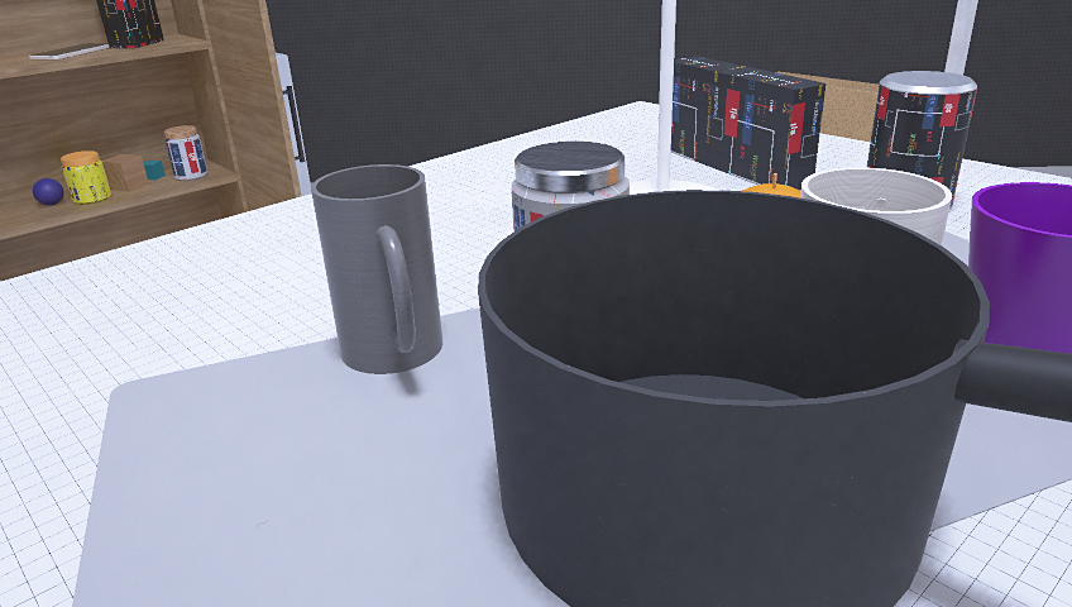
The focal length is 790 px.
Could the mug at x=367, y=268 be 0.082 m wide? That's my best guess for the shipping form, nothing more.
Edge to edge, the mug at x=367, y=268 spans 0.062 m.
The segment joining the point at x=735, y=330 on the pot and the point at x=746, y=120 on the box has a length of 0.38 m.
